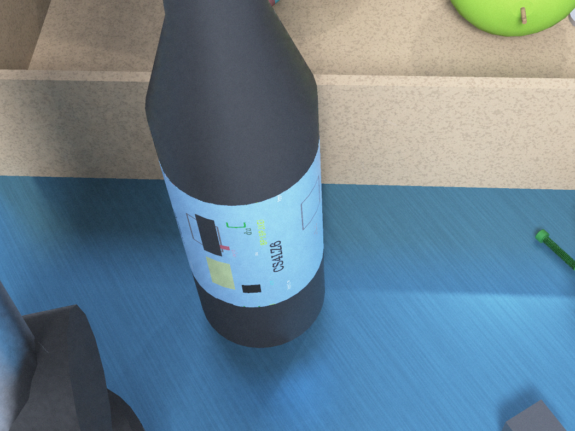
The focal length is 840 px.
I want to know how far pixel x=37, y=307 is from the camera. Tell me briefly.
In camera coordinates, pixel x=37, y=307 has a depth of 16 inches.
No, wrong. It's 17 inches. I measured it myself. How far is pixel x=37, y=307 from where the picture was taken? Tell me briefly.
Along the camera's viewing axis, pixel x=37, y=307 is 17 inches out.
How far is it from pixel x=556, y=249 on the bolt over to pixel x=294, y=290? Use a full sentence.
The 3D distance between pixel x=556, y=249 on the bolt and pixel x=294, y=290 comes to 5.8 inches.
